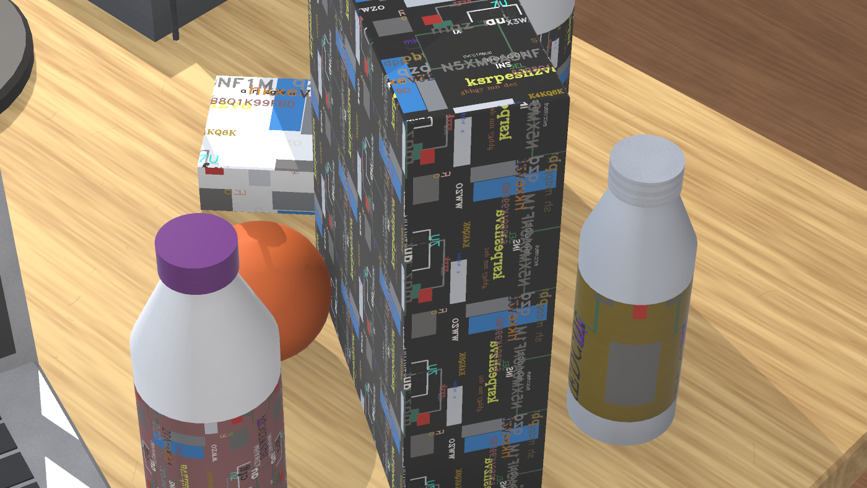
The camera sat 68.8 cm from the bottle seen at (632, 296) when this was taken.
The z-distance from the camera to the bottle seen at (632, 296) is 68.8 cm.
